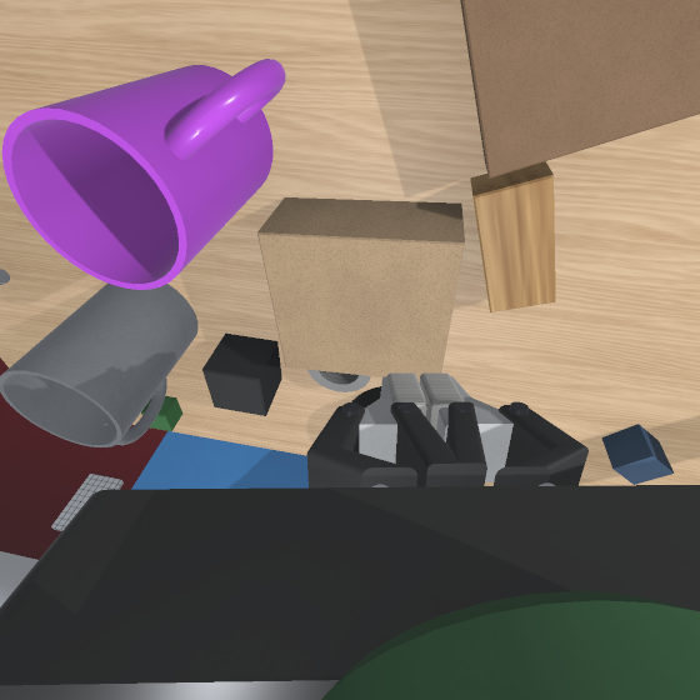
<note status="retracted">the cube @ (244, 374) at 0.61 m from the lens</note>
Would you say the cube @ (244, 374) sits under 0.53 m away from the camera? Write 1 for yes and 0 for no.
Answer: 1
